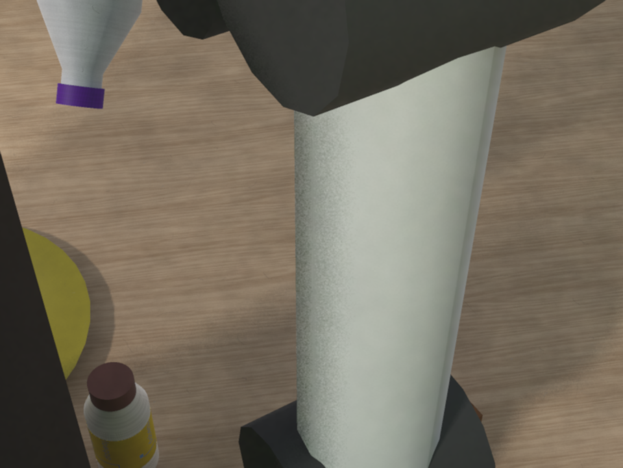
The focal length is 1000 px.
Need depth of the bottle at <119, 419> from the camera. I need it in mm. 646
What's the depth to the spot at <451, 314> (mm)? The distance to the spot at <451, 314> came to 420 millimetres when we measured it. 420
